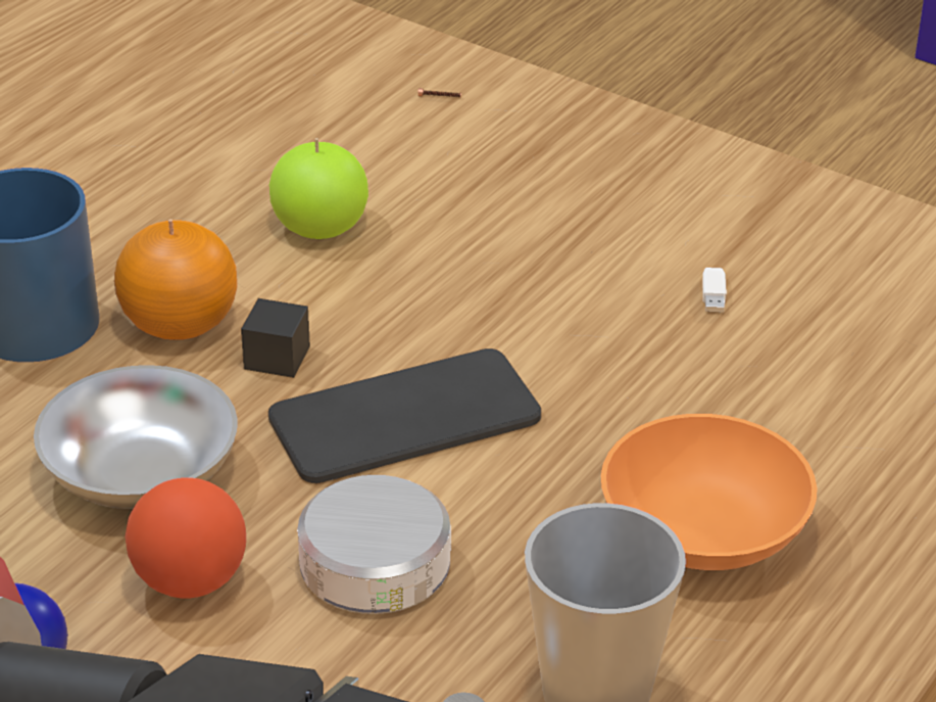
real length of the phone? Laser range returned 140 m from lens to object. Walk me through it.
140 m can't be right, so I'll go by the picture.
Depth ≈ 135.5 cm
Edge pixels: (283, 446), (522, 382)
Size in the image = √((522 - 283)² + (446 - 382)²) = 247 px
Focal length ≈ 2230 px
Actual size = depth × size in the image / focal length = 135.5 × 247 / 2230 = 15.0 cm
